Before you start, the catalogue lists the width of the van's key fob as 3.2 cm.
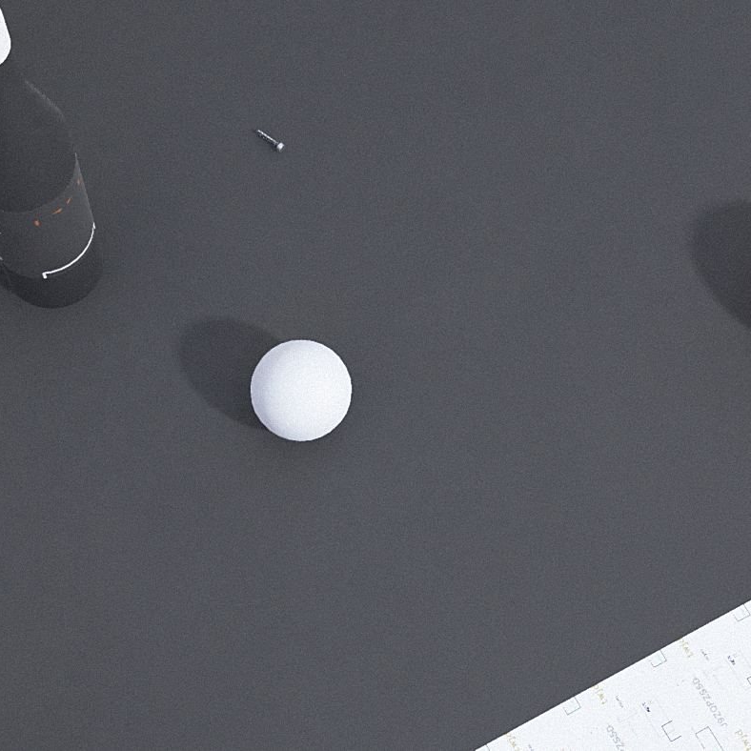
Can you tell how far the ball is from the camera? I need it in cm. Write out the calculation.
Physical size ≈ 5.5 cm
Edge pixels: (251, 390), (351, 390)
Size in pixels = 351 − 251 = 100 px
Focal length ≈ 1270 px
Distance = focal length × physical size / size in pixels = 1270 × 5.5 / 100 = 69.8 cm
